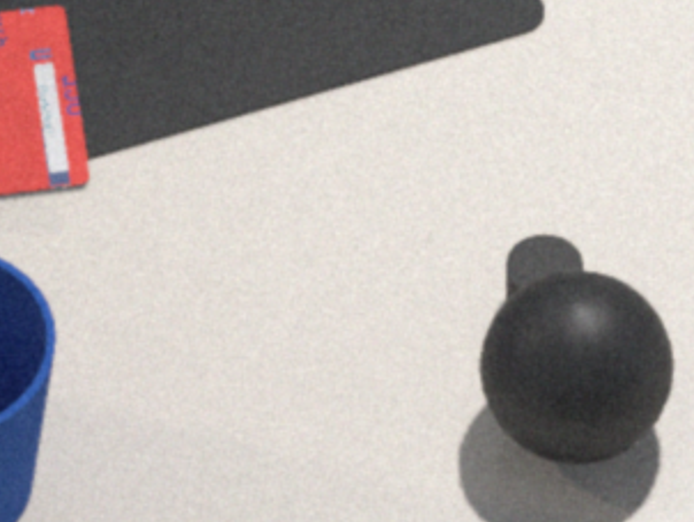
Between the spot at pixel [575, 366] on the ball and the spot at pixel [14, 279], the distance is 0.2 metres.
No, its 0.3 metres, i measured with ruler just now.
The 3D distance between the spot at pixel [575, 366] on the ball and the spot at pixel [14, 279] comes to 0.3 metres.
